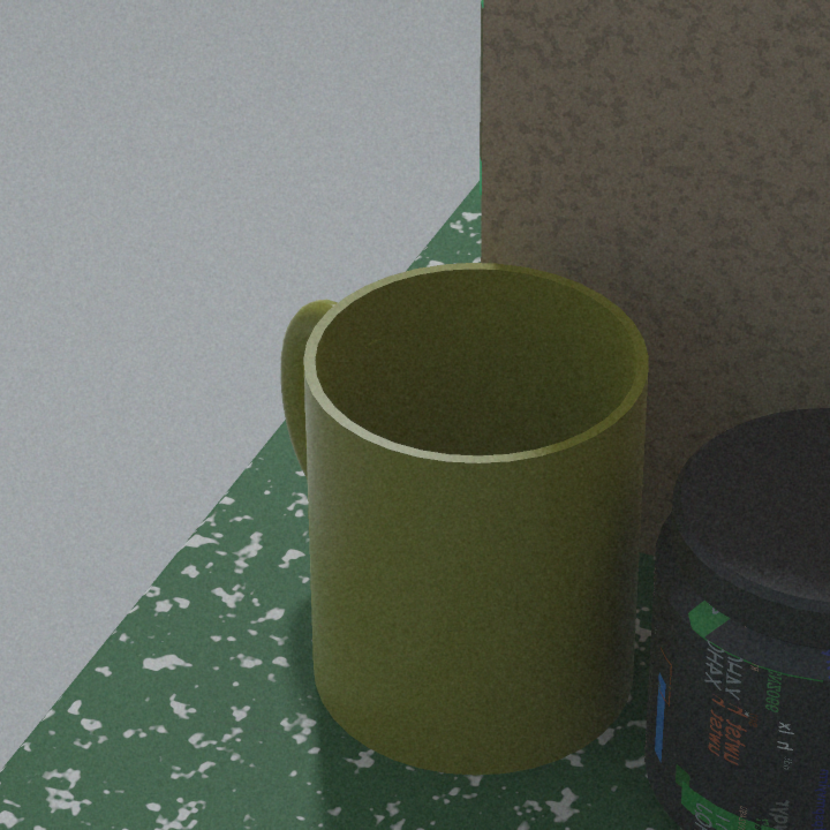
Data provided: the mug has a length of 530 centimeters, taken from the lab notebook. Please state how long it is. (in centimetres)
I think there's been a mix-up: it looks like 13.8 centimeters, not 530 centimeters.
